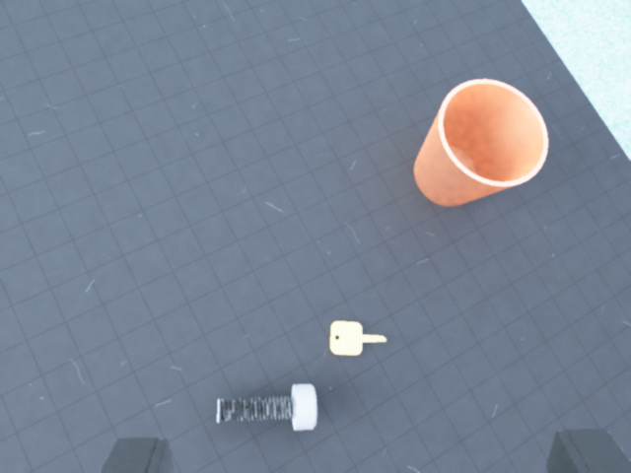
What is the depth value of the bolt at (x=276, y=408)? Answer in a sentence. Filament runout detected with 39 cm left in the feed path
The distance between the lens and the bolt at (x=276, y=408) is 34.1 cm.
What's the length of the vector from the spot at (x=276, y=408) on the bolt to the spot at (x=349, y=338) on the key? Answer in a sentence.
The spot at (x=276, y=408) on the bolt and the spot at (x=349, y=338) on the key are 7.7 cm apart.
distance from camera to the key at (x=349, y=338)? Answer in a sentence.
Seen from the camera, the key at (x=349, y=338) lies at a depth of 38.1 cm.
